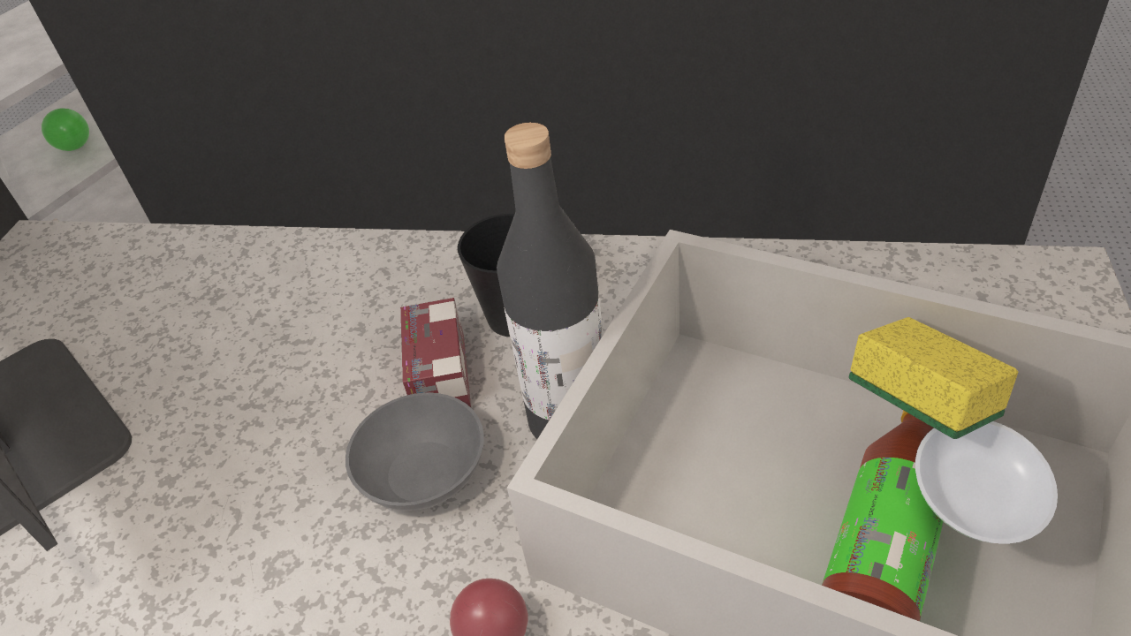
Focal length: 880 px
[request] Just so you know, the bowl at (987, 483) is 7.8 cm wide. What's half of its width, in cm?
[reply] 3.9
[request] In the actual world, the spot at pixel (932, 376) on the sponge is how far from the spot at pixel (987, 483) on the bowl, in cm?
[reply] 8
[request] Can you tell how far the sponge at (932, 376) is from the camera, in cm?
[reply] 53.2
